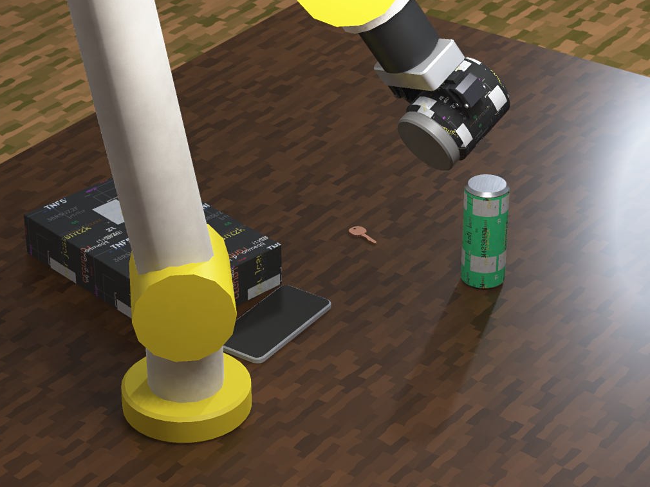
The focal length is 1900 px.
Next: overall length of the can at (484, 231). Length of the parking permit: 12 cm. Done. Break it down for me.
Distance from the camera: about 226.9 cm
Edges: (482, 289), (487, 174)
Size in the image = sqrt((487 - 482)^2 + (289 - 174)^2) = 115 px
Real size = distance from the camera * size in the image / focal length = 226.9 * 115 / 1900 = 13.7 cm
